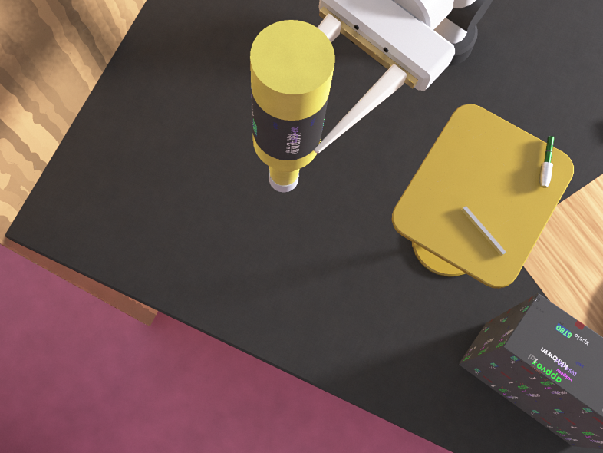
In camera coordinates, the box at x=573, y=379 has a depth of 61.6 cm.
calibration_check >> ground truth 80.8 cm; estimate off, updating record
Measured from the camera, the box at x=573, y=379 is 80.8 cm away.
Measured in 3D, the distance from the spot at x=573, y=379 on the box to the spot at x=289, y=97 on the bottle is 47.7 cm.
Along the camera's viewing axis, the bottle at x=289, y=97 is 63.7 cm out.
